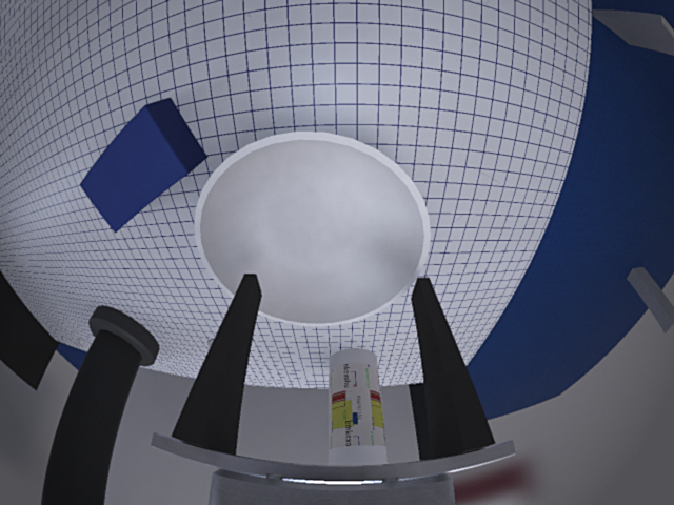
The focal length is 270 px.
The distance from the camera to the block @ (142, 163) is 93 millimeters.
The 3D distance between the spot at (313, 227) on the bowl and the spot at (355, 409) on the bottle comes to 141 millimeters.
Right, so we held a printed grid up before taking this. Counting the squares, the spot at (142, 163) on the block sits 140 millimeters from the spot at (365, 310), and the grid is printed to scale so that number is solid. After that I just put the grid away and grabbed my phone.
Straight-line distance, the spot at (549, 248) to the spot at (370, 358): 1446 millimeters.
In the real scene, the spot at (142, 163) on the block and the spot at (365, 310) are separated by 140 millimeters, point to point.
